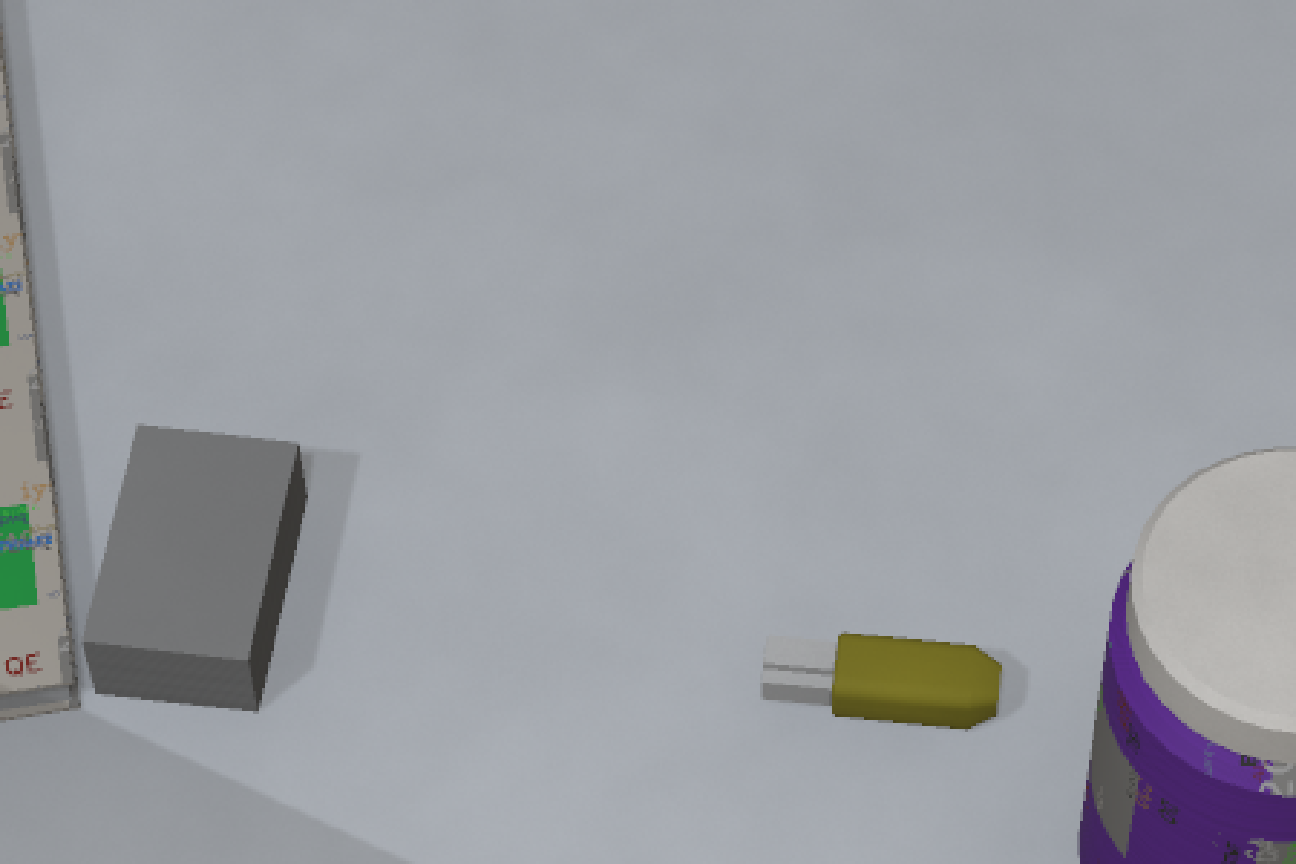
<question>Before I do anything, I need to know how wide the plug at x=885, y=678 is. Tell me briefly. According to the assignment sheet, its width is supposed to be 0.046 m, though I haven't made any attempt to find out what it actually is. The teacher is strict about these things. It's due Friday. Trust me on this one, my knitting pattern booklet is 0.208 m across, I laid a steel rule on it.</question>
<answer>Roughly 0.017 m.</answer>
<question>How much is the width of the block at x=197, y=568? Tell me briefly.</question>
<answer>Approximately 0.038 m.</answer>
